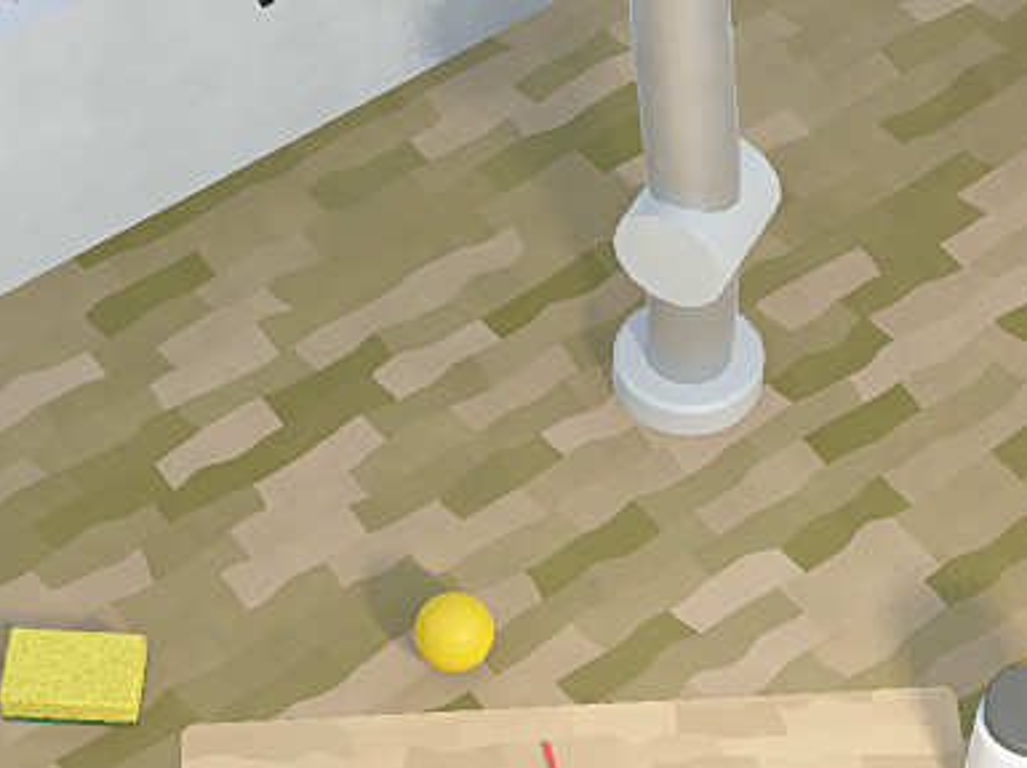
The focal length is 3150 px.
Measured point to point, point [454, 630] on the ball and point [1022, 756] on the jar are 0.4m apart.
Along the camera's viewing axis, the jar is 2.1m out.
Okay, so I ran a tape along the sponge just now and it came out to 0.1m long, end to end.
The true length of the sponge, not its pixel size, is 0.1m.
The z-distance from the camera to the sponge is 2.3m.
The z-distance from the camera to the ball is 2.3m.
